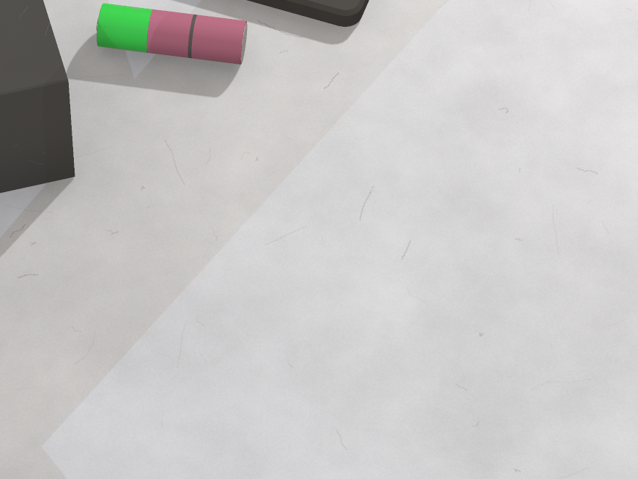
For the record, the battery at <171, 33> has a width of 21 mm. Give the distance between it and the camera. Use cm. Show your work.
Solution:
Real size ≈ 2.1 cm, as given
Edge pixels: (168, 54), (174, 11)
Size in the image = √((174 − 168)² + (54 − 11)²) = 43 px
Focal length ≈ 2290 px
Distance from the camera = focal length × real size / size in the image = 2290 × 2.1 / 43 = 111.8 cm
